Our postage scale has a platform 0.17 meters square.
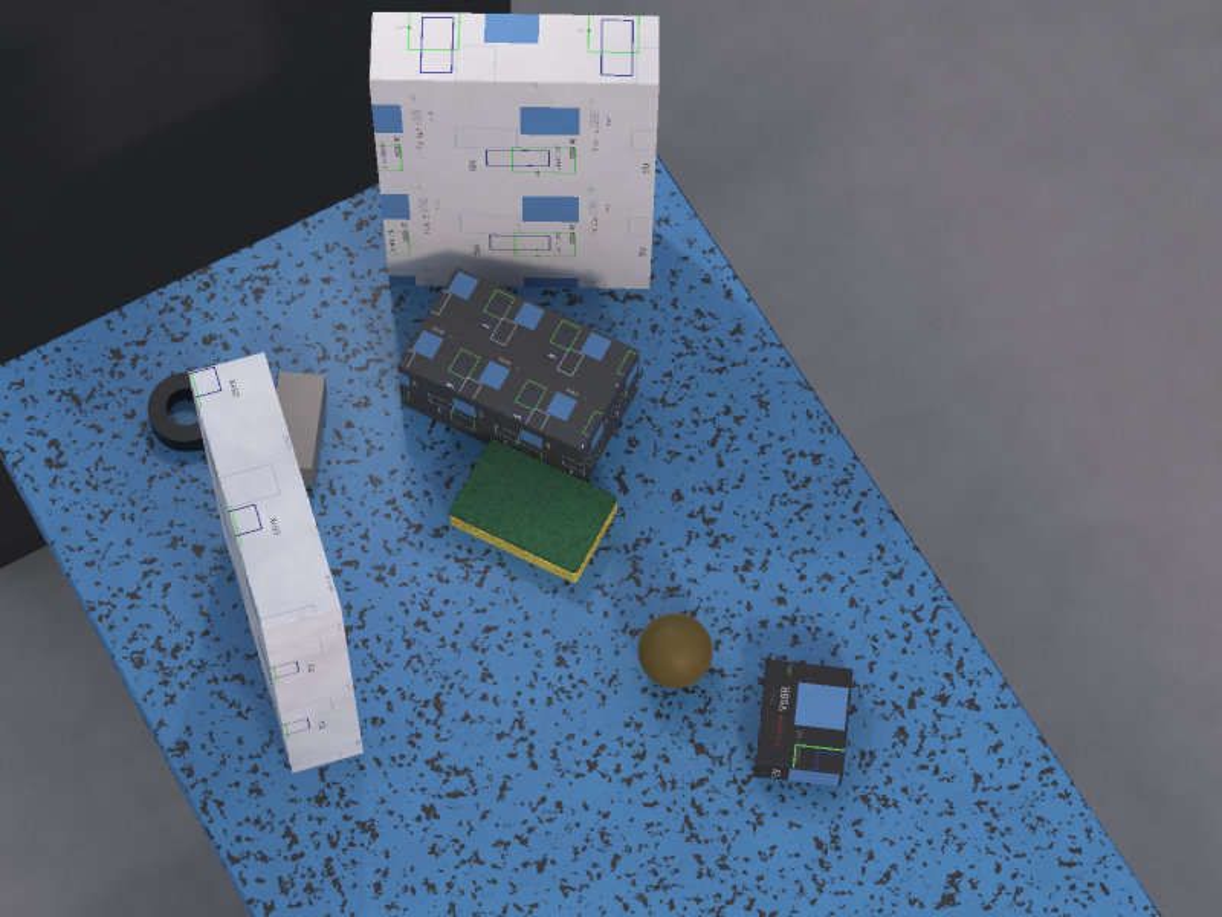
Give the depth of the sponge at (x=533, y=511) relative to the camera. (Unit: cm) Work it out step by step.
Physical span: about 11.4 cm
Endpoints: (467, 479), (600, 541)
Span in the image = sqrt((600 - 467)^2 + (541 - 479)^2) = 147 px
Focal length: about 3410 px
Distance from the camera = focal length * physical span / span in the image = 3410 * 11.4 / 147 = 264.4 cm
